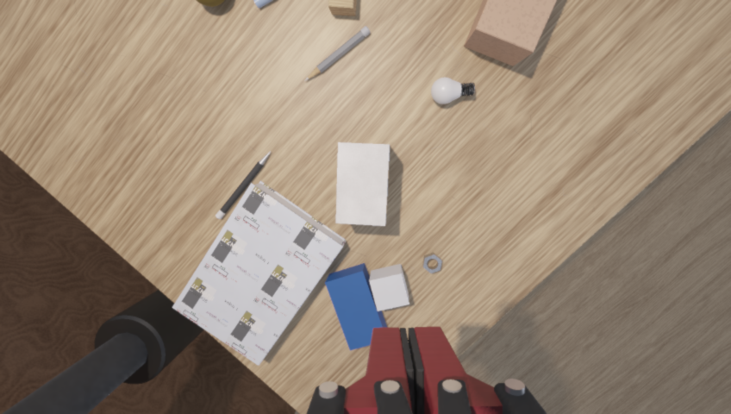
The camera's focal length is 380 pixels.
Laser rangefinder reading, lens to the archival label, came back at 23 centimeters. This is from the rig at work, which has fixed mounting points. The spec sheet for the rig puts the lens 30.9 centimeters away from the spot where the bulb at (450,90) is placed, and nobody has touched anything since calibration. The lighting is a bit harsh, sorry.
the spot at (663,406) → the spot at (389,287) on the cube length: 132.1 centimeters.
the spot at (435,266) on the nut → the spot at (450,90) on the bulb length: 15.7 centimeters.
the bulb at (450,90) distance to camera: 30.9 centimeters.
